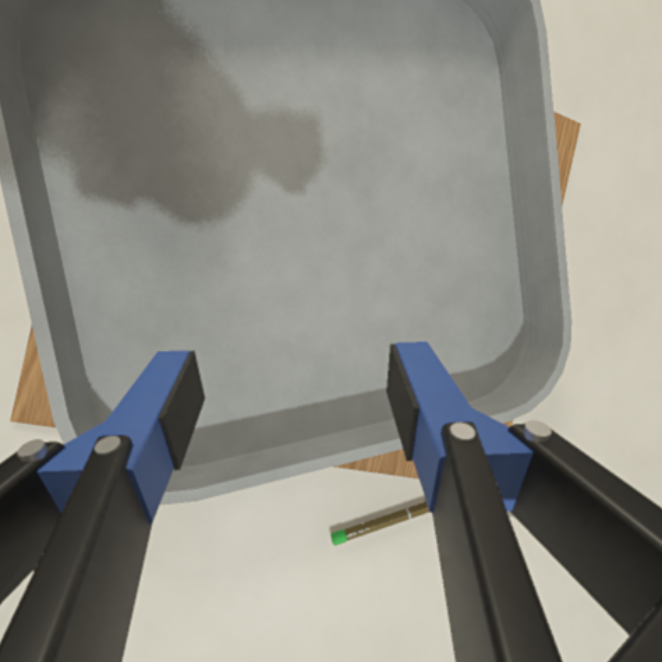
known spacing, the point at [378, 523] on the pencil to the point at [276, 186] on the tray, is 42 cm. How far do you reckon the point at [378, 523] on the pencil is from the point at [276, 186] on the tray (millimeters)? 420 millimetres
